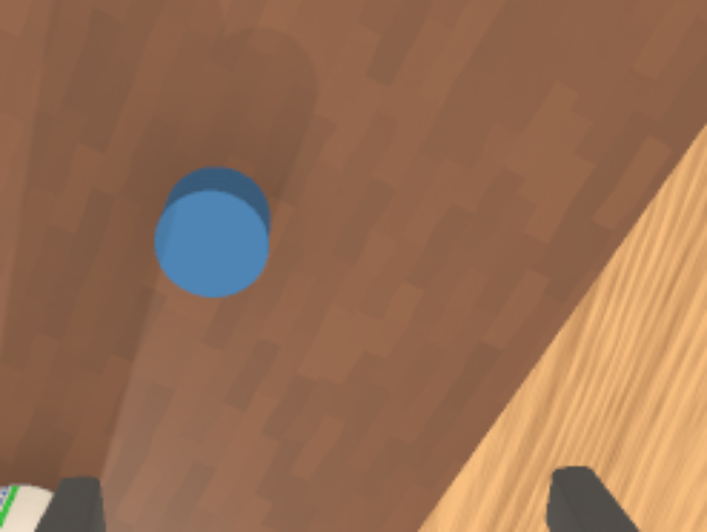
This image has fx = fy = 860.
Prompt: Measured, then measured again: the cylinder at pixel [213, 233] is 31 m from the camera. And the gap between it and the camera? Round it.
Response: It looks closer to 31cm, so I'd double-check that 31 m.

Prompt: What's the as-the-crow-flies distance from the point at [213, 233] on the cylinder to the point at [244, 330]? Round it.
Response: Approximately 6cm.

